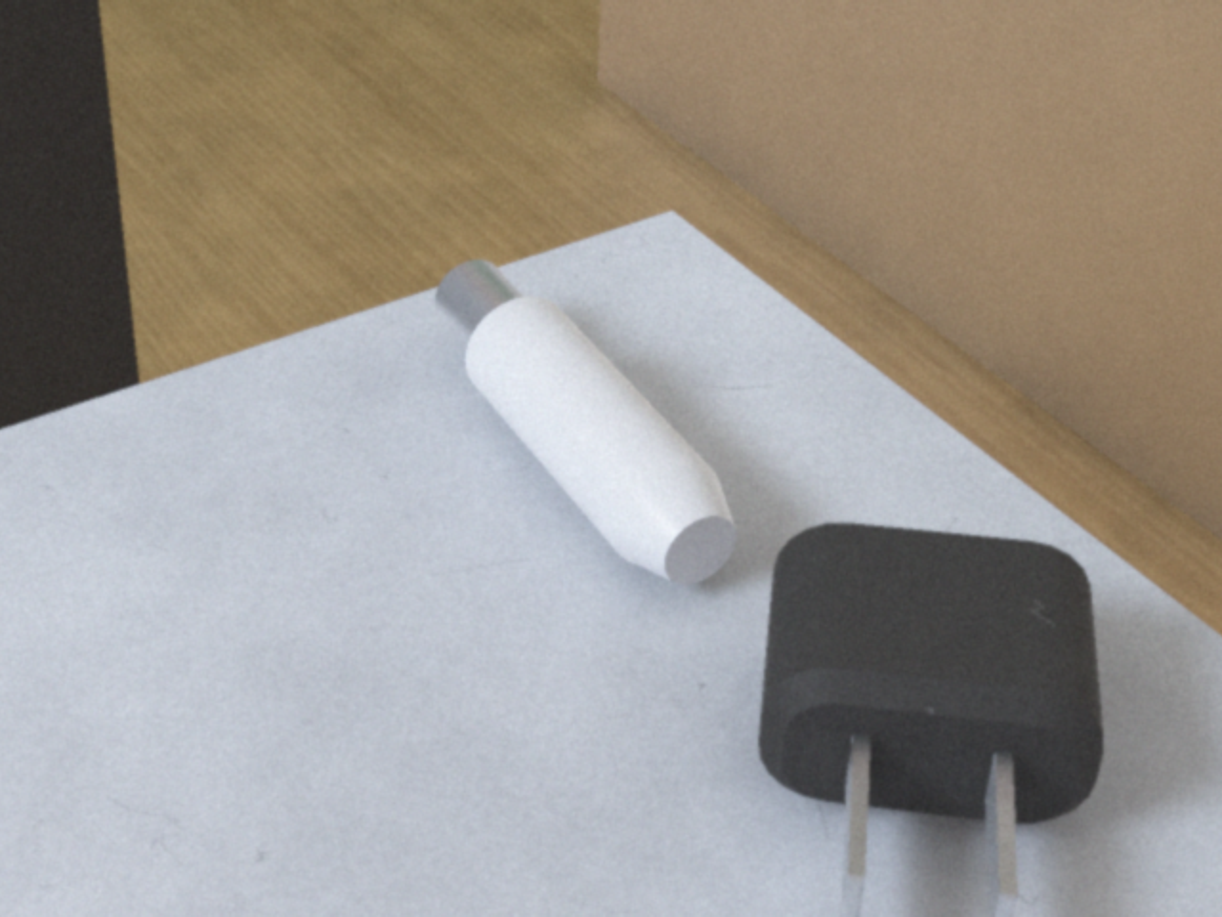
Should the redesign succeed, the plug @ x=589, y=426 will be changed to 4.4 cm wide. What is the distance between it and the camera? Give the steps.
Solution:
Real span: about 1.3 cm
Edge pixels: (540, 461), (625, 381)
Span in pixels = sqrt((625 - 540)^2 + (461 - 381)^2) = 117 px
Focal length: about 2280 px
Distance from the camera = focal length * real span / span in pixels = 2280 * 1.3 / 117 = 25.3 cm
